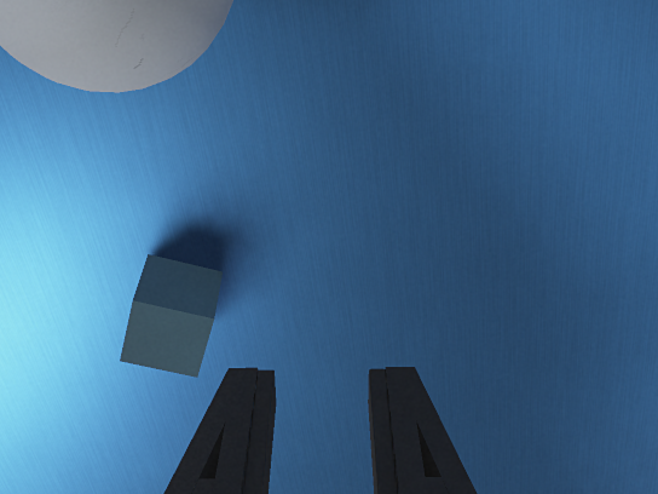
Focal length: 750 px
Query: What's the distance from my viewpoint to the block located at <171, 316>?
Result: Estimated at 209 millimetres.
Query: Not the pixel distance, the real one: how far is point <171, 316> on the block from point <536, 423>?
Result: Straight line: 137 millimetres.
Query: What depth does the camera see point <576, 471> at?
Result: That's 281 millimetres.
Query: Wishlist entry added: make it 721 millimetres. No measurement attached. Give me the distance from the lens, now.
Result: 281 millimetres from the camera.
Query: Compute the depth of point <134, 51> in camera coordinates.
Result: I'd say 140 millimetres.
